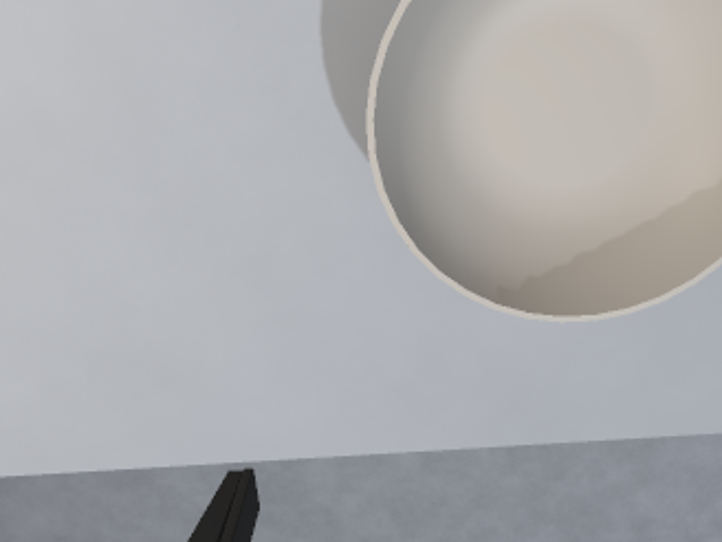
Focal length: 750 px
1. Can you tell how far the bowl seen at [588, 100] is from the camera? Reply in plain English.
Looks like 0.328 m.
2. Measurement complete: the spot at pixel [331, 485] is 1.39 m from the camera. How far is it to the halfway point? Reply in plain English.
It works out to 0.695 m.
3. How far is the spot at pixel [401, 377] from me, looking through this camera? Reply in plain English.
The camera is 0.397 m from the spot at pixel [401, 377].
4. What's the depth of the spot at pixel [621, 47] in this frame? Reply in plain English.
That's 0.318 m.
